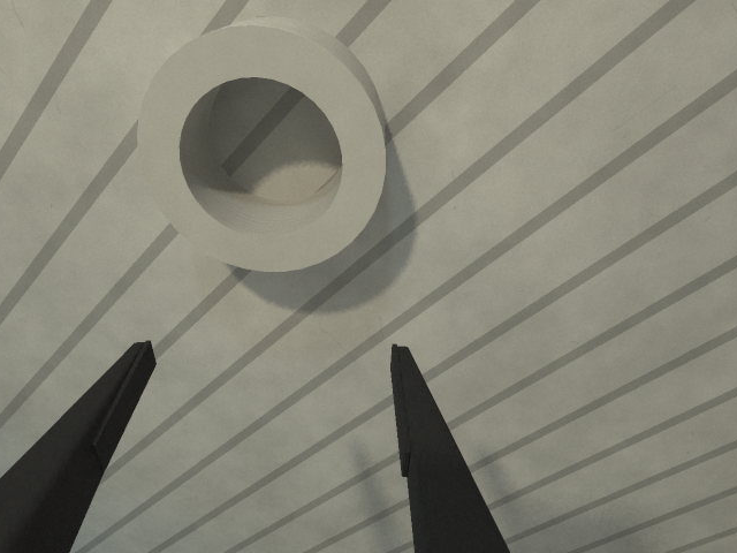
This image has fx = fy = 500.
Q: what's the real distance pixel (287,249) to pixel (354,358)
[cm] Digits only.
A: 12.5
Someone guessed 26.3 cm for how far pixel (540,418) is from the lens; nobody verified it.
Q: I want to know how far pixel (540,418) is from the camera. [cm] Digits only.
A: 37.3
